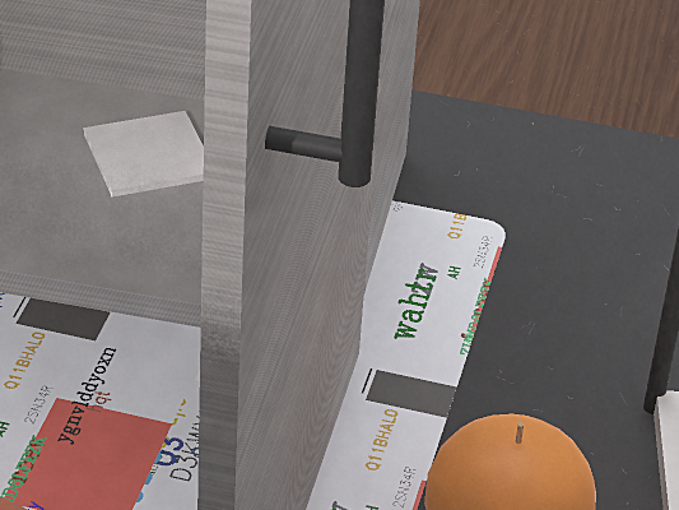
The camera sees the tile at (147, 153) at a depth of 115.4cm.
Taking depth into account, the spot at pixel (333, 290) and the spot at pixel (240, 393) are 18.1cm apart.
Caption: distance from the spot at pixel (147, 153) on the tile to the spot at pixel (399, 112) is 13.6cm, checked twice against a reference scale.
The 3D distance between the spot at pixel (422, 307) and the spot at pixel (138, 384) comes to 15.2cm.
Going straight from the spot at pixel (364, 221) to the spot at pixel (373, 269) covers 12.5cm.
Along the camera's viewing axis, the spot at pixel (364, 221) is 99.4cm out.
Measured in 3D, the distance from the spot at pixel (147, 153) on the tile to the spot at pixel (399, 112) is 13.6cm.
